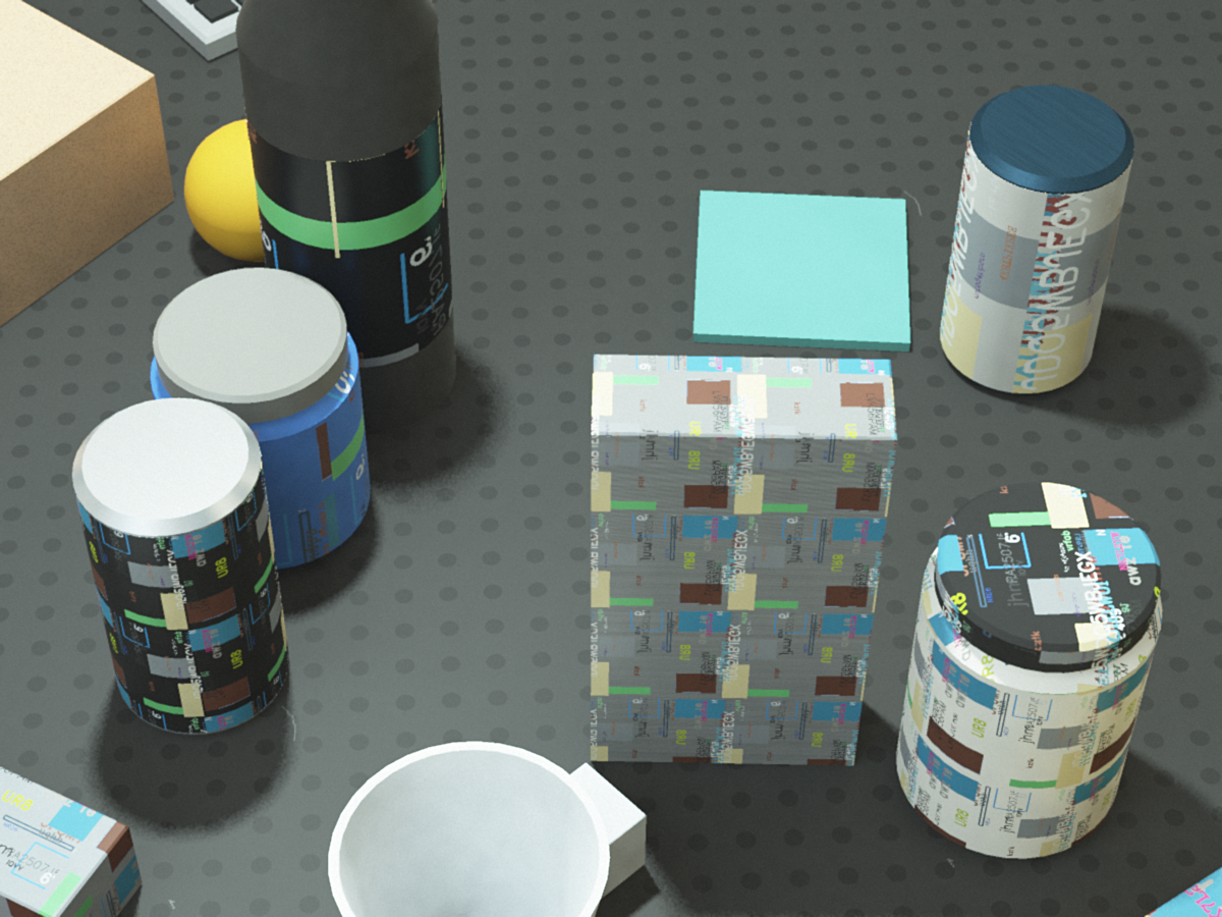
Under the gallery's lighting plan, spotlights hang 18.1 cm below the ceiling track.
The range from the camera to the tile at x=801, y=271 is 111.6 cm.
